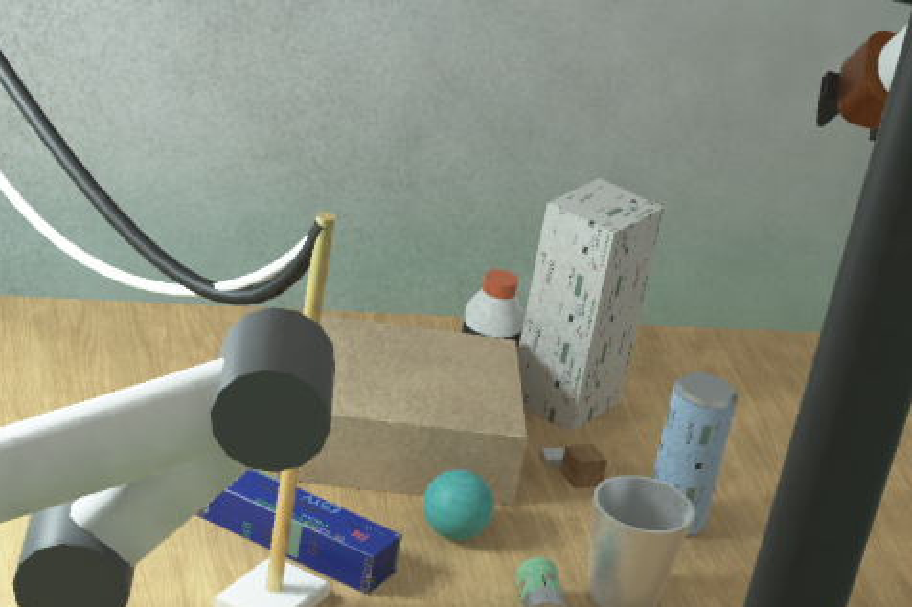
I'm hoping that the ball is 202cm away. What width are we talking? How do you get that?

Depth ≈ 196.1 cm
Endpoints: (424, 504), (491, 504)
Apparent size = 491 − 424 = 67 px
Focal length ≈ 2460 px
Actual size = depth × apparent size / focal length = 196.1 × 67 / 2460 = 5.3 cm
